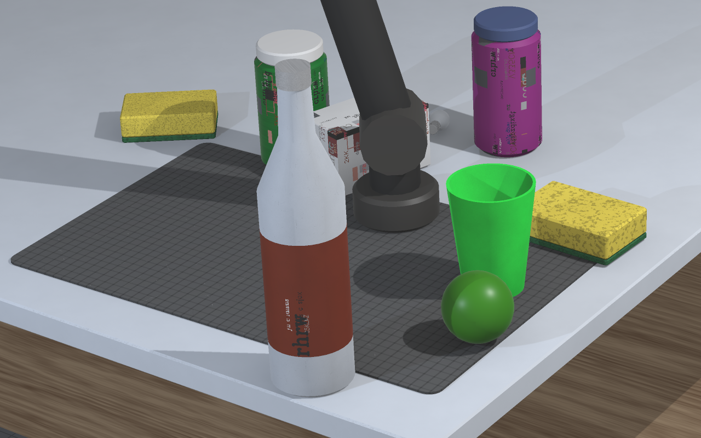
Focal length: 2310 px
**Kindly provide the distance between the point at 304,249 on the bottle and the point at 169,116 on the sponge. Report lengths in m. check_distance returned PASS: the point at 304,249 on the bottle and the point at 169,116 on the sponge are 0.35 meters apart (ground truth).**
0.35 meters

